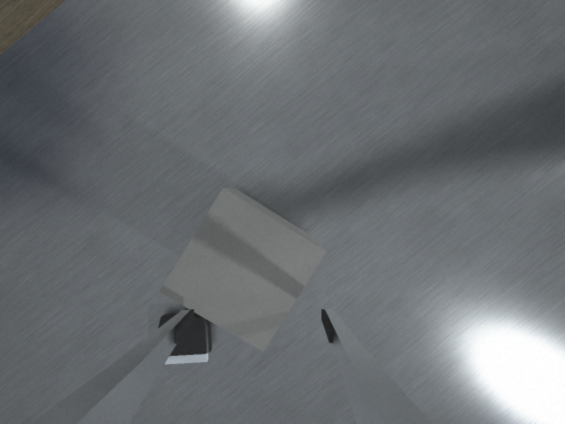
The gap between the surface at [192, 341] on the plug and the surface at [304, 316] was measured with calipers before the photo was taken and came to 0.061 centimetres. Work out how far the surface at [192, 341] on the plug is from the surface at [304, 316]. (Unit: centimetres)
Roughly 8 centimetres. The 0.061 centimetres figure must have the wrong number or unit.
